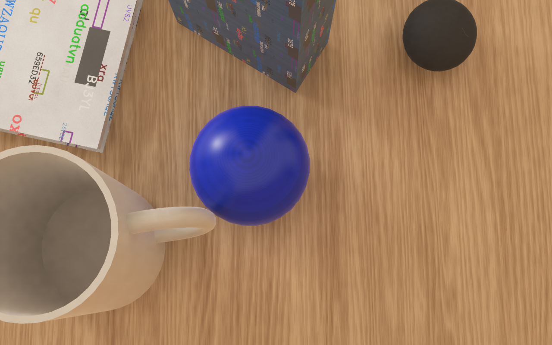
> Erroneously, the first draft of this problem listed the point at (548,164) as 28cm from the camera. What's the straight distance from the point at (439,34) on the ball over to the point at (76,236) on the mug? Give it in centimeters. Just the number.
24
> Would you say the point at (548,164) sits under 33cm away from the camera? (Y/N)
N
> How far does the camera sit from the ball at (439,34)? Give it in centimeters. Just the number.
37
